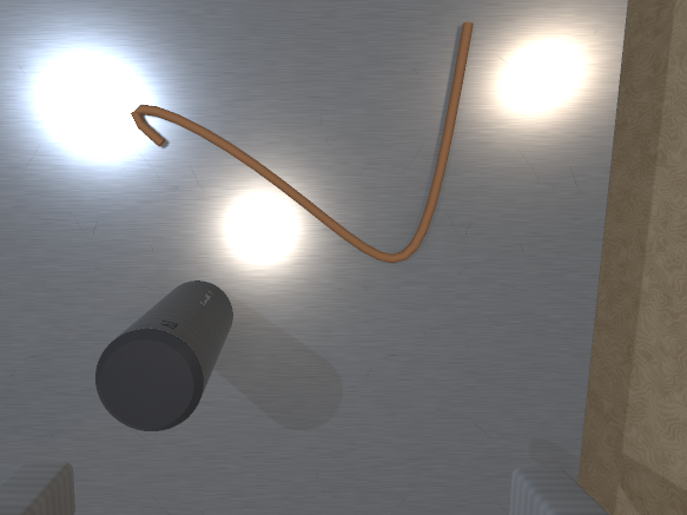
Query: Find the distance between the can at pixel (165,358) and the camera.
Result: Roughly 21.2 cm from the viewpoint.
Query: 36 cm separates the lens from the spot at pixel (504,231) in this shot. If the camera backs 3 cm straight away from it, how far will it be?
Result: That comes to 39 cm.
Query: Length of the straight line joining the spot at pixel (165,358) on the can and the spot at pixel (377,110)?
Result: 22.5 cm
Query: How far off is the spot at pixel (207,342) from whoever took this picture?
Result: 24.2 cm.
